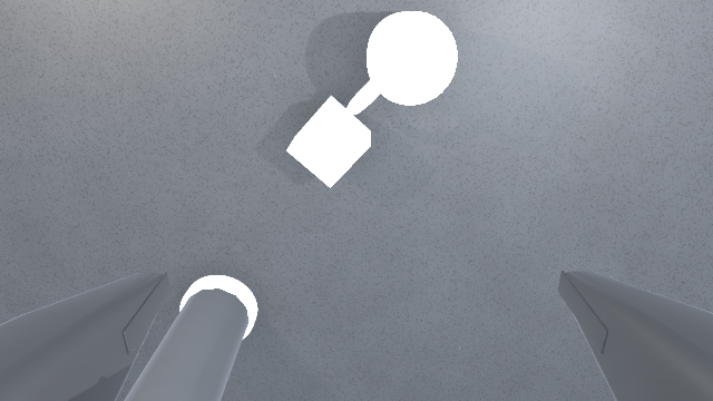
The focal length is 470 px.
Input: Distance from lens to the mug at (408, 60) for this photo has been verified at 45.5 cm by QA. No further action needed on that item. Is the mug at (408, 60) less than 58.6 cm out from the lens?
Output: Yes.
